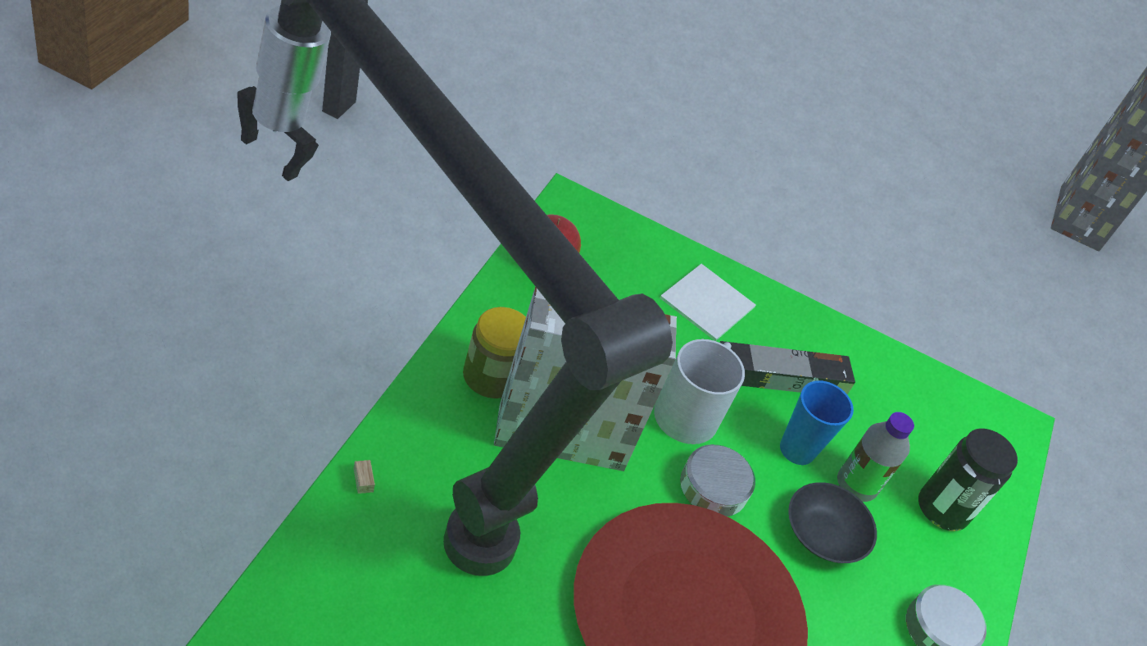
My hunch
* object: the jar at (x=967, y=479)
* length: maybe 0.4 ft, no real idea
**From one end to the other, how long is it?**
0.5 ft

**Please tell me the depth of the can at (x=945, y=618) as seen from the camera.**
4.4 ft

